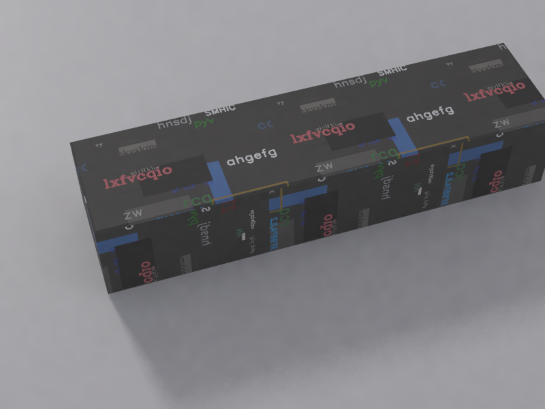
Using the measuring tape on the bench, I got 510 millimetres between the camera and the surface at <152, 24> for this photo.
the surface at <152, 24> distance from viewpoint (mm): 510
